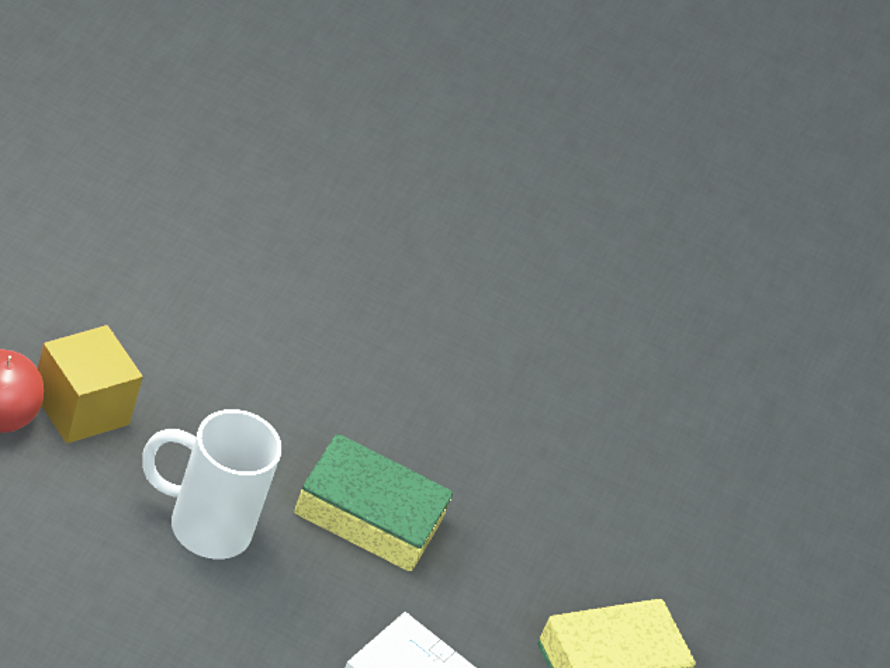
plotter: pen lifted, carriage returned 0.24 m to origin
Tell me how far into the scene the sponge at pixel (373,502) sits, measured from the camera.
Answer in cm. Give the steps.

Real span ≈ 10.9 cm
Edge pixels: (312, 472), (433, 532)
Span in pixels = √((433 - 312)² + (532 - 472)²) = 135 px
Focal length ≈ 2960 px
Distance = focal length × real span / span in pixels = 2960 × 10.9 / 135 = 239.0 cm
